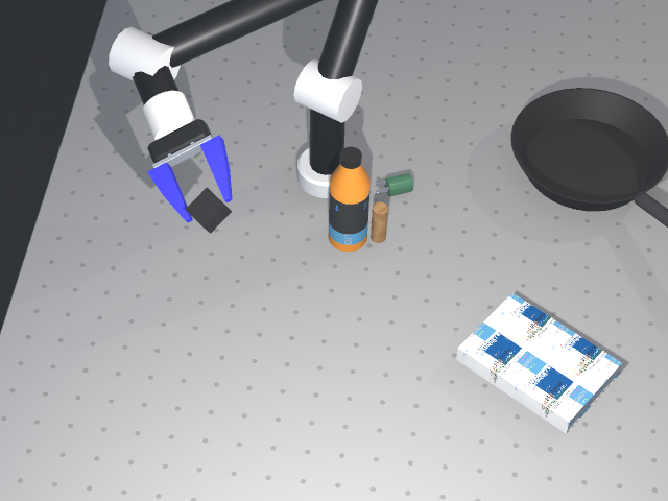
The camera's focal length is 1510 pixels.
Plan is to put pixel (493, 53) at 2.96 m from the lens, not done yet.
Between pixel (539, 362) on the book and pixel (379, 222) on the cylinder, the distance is 0.31 m.
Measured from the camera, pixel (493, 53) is 2.46 m away.
